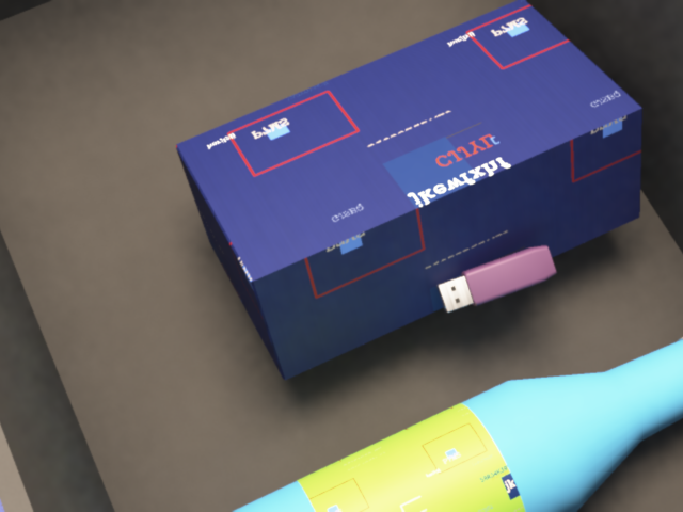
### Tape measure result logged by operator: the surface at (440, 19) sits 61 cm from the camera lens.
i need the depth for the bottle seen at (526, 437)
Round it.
It's 47 cm away.

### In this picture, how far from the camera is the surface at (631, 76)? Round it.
Depth: 53 cm.

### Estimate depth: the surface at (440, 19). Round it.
61 cm from the camera.

